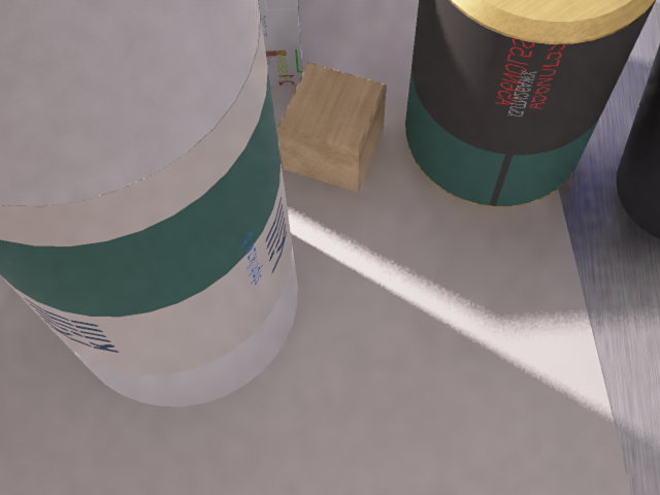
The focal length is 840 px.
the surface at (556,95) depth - 266 millimeters
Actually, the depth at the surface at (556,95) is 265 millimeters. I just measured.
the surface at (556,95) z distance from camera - 265 millimeters
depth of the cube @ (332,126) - 317 millimeters
